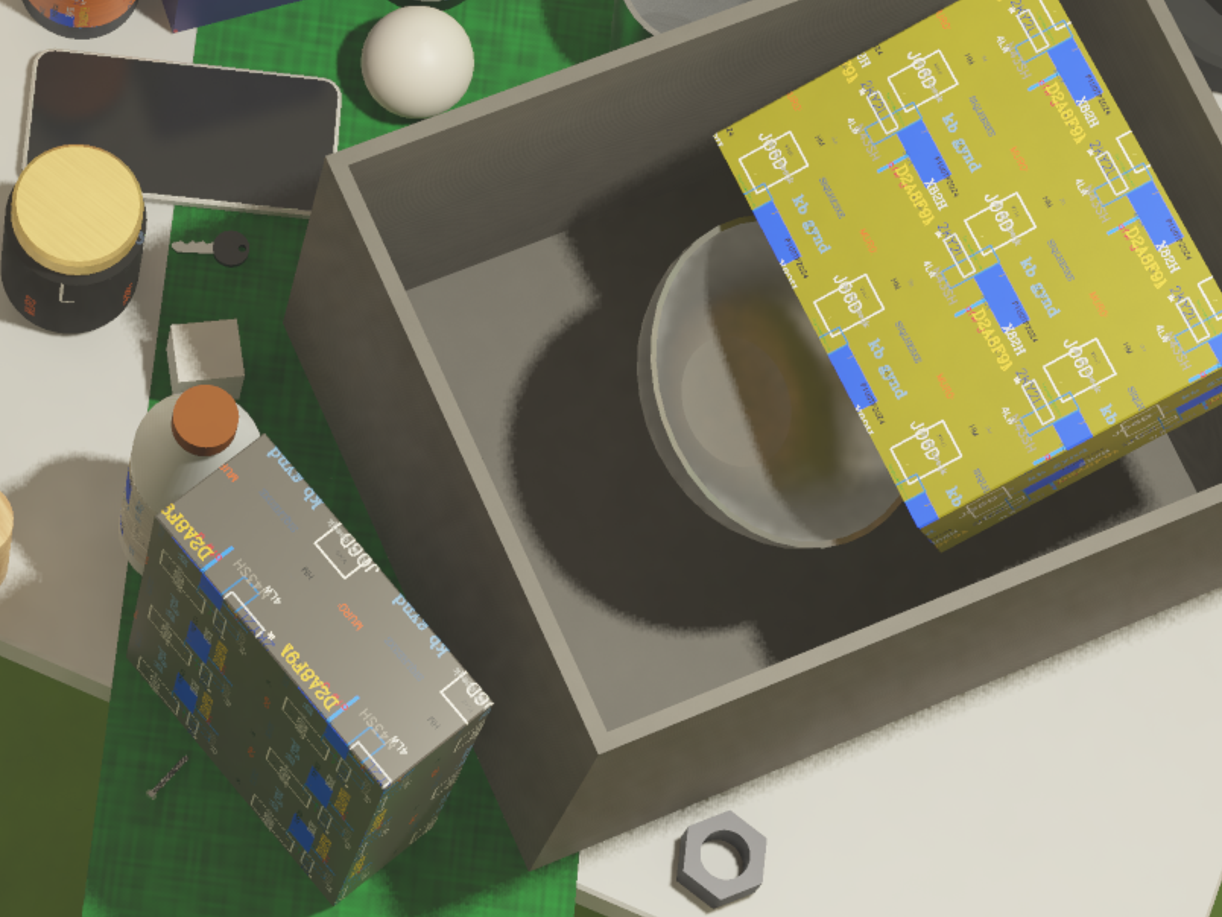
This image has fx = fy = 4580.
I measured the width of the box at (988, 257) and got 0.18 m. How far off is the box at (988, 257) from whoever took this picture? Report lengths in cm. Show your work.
Actual span = 18.0 cm (your figure)
Edges: (823, 347), (1150, 169)
Span in pixels = sqrt((1150 - 823)**2 + (347 - 169)**2) = 372 px
Distance from the camera = focal length * actual span / span in pixels = 4580 * 18.0 / 372 = 221.6 cm
